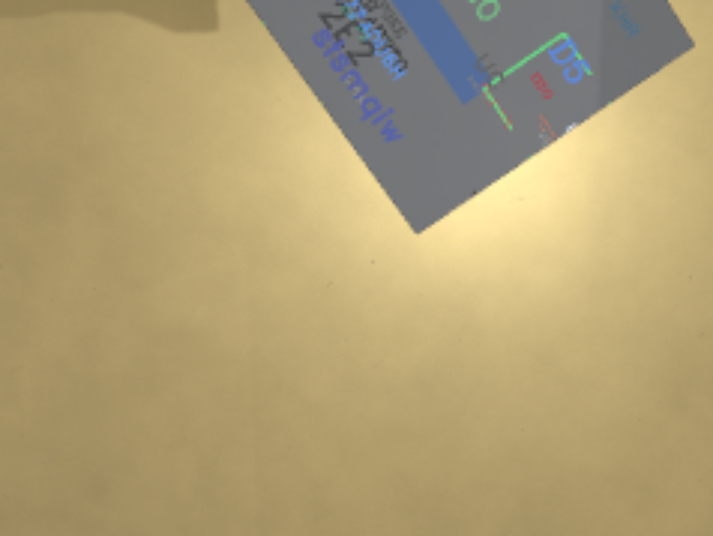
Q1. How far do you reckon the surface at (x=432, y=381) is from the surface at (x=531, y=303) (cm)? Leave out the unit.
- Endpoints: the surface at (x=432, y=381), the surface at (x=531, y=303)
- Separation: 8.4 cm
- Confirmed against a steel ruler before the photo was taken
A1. 8.4

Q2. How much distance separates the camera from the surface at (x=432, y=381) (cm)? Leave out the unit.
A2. 63.3

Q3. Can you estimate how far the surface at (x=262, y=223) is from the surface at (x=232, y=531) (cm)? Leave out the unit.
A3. 21.9

